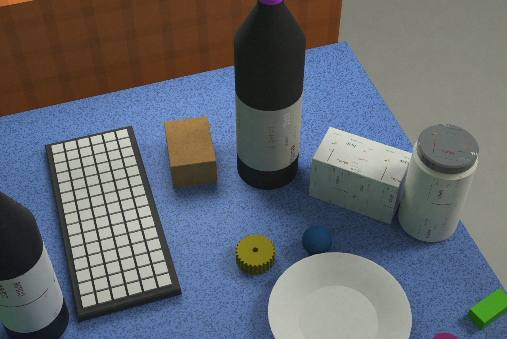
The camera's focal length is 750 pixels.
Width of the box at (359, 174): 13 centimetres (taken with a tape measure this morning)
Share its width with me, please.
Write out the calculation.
True size = 13.0 cm (as stated)
There's nothing to calculate: the width is 13.0 cm.
